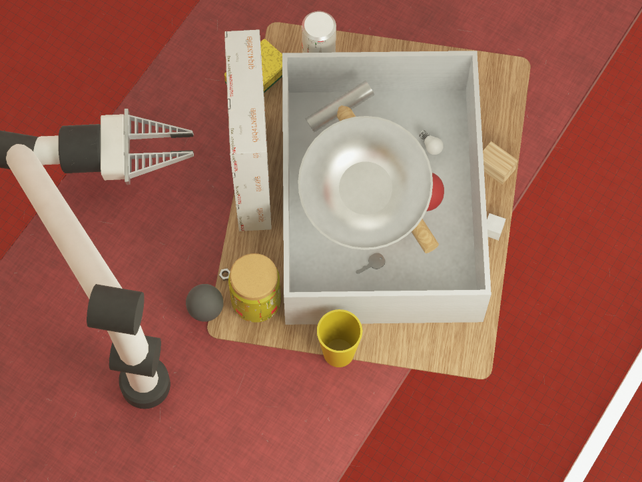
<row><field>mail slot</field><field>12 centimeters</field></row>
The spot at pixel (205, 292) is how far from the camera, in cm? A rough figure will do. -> 239
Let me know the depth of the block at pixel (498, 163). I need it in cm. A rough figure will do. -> 250
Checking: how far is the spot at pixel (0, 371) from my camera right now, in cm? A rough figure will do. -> 240
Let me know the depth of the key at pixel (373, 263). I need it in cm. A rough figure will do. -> 246
